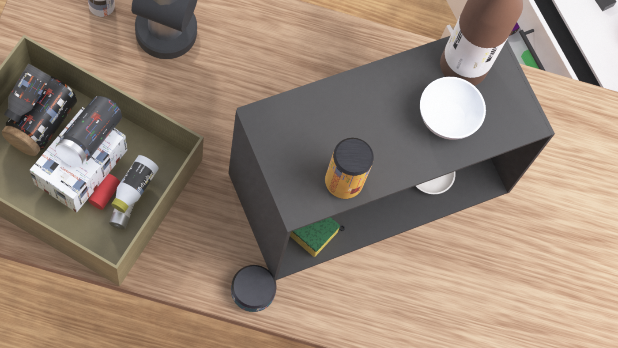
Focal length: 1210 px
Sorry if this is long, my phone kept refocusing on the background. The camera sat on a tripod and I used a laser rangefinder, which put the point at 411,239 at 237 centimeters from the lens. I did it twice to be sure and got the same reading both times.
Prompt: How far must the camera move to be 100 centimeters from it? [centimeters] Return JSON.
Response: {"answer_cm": 137}

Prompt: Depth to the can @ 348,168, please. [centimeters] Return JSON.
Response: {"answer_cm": 194}

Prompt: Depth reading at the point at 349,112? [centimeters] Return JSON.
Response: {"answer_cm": 211}

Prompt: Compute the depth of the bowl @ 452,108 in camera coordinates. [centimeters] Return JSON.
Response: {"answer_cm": 213}

